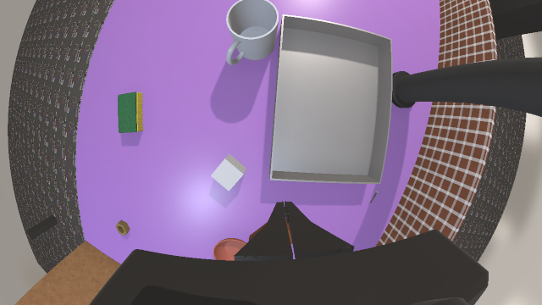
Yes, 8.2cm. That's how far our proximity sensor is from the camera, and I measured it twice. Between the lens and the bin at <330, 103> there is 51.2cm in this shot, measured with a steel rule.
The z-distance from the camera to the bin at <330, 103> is 51.2cm.
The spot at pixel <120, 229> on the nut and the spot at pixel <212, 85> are 65.4cm apart.
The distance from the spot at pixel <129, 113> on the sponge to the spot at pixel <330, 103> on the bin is 58.9cm.
